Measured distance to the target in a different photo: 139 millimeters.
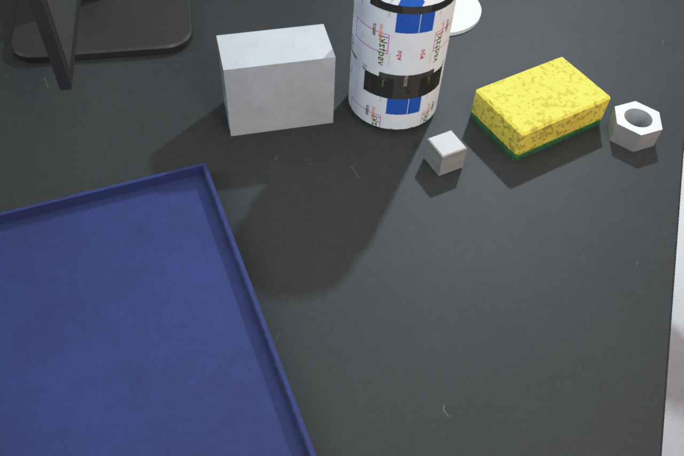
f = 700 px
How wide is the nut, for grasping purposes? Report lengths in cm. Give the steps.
Distance ≈ 61.2 cm
Opposite edges: (611, 114), (657, 137)
Size in the image = √((657 - 611)² + (137 - 114)²) = 51 px
True size = distance · size in the image / focal length = 61.2 · 51 / 700 = 4.5 cm
